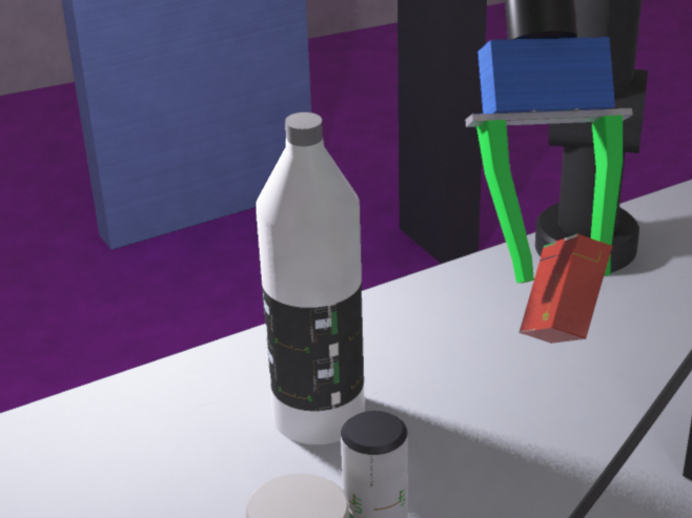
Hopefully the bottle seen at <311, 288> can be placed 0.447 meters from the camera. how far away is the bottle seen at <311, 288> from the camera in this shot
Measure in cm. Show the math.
Real size ≈ 8.6 cm
Opposite edges: (262, 280), (361, 276)
Size in the image = √((361 − 262)² + (280 − 276)²) = 99 px
Focal length ≈ 1350 px
Distance = focal length × real size / size in the image = 1350 × 8.6 / 99 = 117.3 cm
